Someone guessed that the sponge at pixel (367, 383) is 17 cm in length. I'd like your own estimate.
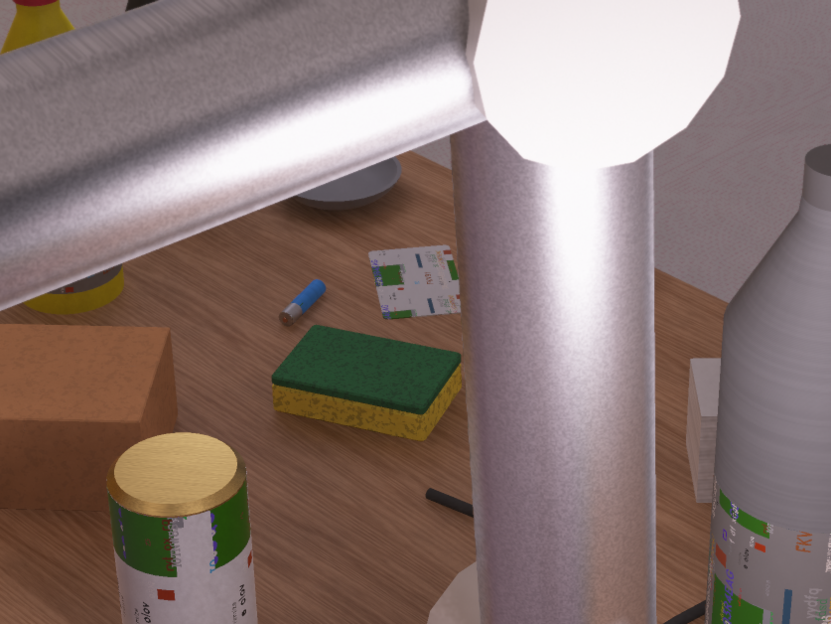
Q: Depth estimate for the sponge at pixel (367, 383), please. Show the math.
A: Actual span: about 10.3 cm
Endpoints: (280, 365), (452, 399)
Span in pixels = sqrt((452 - 280)^2 + (399 - 365)^2) = 175 px
Focal length: about 2220 px
Distance from the camera = focal length * actual span / span in pixels = 2220 * 10.3 / 175 = 130.7 cm
